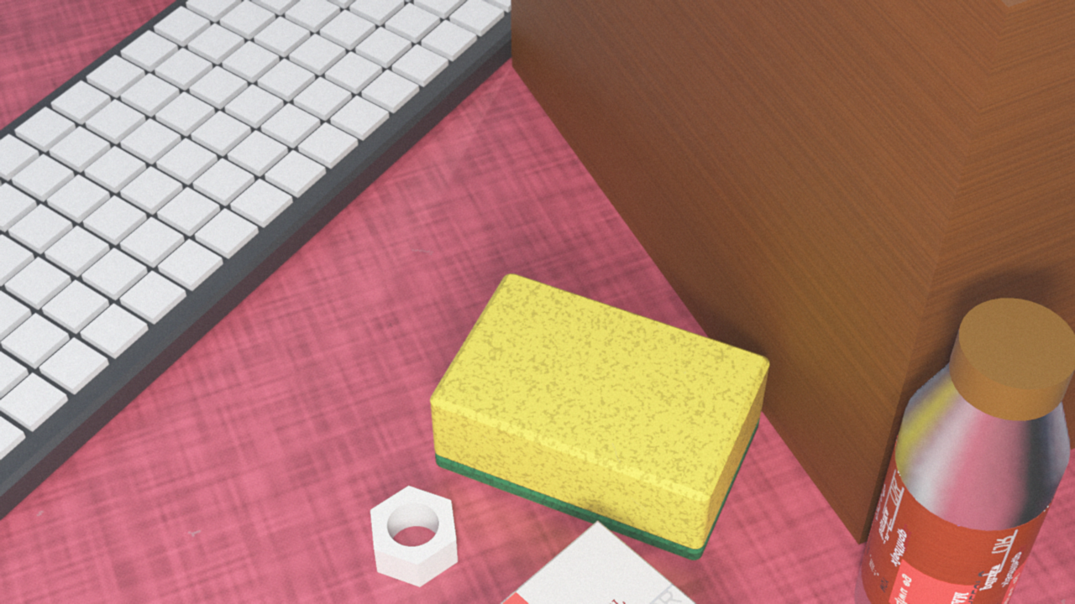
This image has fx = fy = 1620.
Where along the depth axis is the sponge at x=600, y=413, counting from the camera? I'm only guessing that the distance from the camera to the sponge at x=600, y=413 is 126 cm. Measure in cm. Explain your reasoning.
True span ≈ 6.9 cm
Edges: (558, 510), (631, 312)
Apparent span = √((631 − 558)² + (510 − 312)²) = 211 px
Distance from the camera = focal length × true span ÷ apparent span = 1620 × 6.9 ÷ 211 = 53.0 cm
